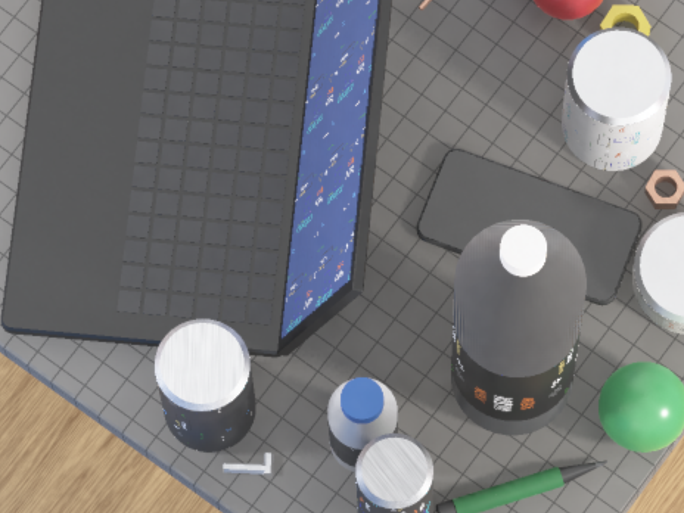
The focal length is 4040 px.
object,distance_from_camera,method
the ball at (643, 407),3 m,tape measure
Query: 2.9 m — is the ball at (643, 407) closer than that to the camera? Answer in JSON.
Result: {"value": false}
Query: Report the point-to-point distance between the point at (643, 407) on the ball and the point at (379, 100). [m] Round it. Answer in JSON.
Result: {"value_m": 0.3}
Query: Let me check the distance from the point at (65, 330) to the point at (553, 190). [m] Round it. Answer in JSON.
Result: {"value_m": 0.4}
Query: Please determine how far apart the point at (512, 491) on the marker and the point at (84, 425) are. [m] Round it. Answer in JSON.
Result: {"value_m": 0.8}
